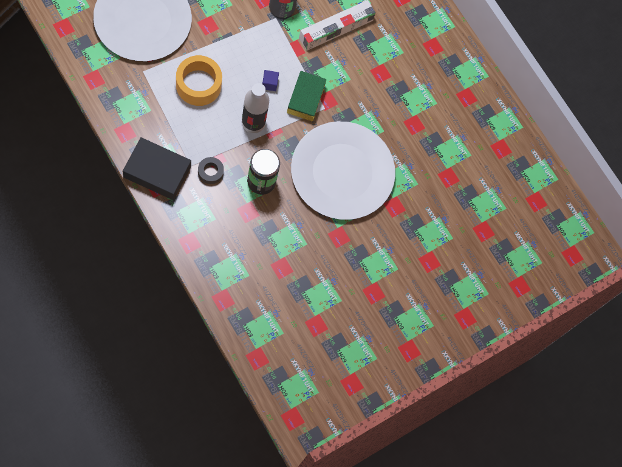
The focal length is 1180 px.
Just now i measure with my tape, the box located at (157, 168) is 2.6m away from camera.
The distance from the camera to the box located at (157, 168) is 2.6m.
